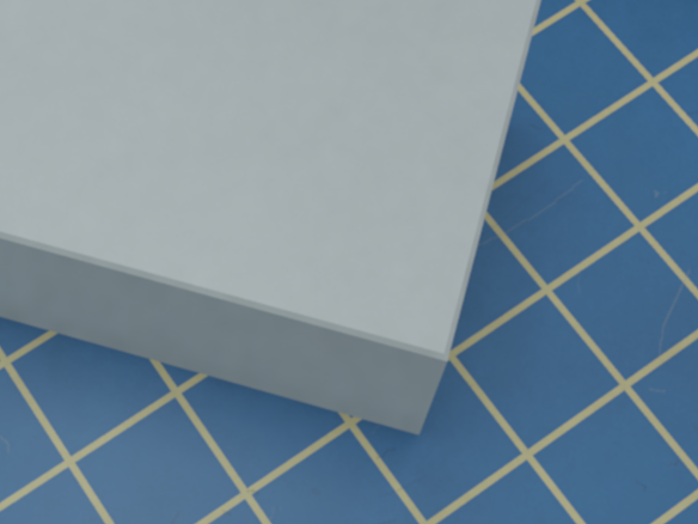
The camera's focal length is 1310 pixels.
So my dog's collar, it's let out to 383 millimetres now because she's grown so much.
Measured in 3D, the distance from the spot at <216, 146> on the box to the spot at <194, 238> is 17 millimetres.
